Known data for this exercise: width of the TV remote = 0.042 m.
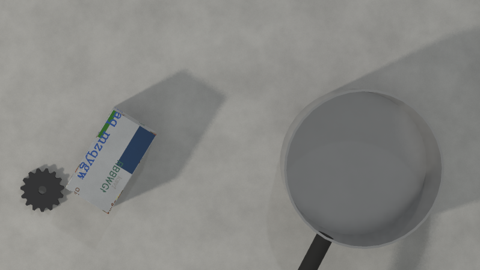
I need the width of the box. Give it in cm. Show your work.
Depth ~ 251.4 cm
Opposite edges: (89, 147), (133, 173)
Size in pixels = sqrt((133 - 89)**2 + (173 - 147)**2) = 51 px
Focal length ~ 1990 px
Physical size = depth * size in pixels / focal length = 251.4 * 51 / 1990 = 6.4 cm
